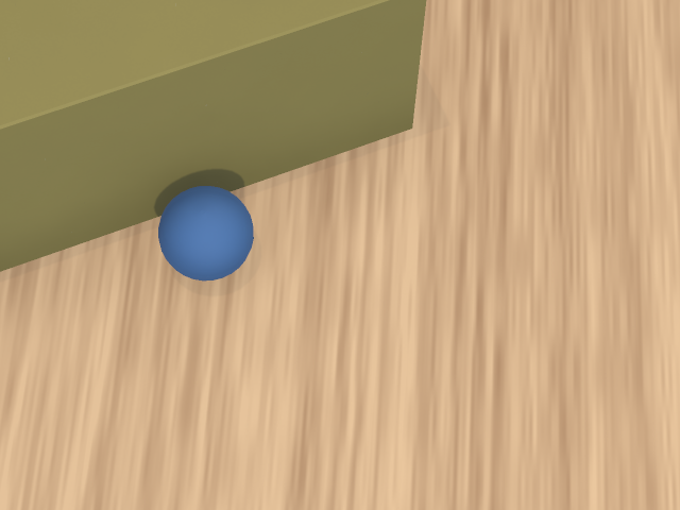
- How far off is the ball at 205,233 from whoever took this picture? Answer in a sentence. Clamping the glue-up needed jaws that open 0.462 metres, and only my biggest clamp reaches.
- Along the camera's viewing axis, the ball at 205,233 is 0.535 metres out.
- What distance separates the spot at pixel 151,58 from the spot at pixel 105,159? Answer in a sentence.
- The distance from the spot at pixel 151,58 to the spot at pixel 105,159 is 0.048 metres.
